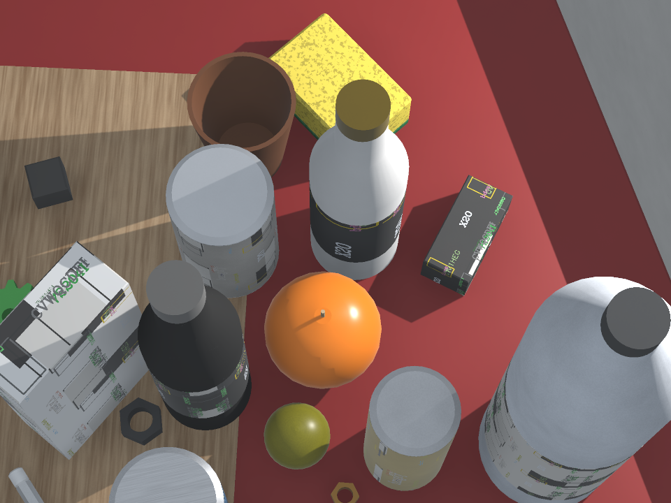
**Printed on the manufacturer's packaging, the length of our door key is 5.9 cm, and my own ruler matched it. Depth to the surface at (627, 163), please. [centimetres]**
About 164.4cm.

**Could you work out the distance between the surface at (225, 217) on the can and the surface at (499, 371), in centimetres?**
About 22.5cm.

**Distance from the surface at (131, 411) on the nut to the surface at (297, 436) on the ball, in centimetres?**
About 11.5cm.

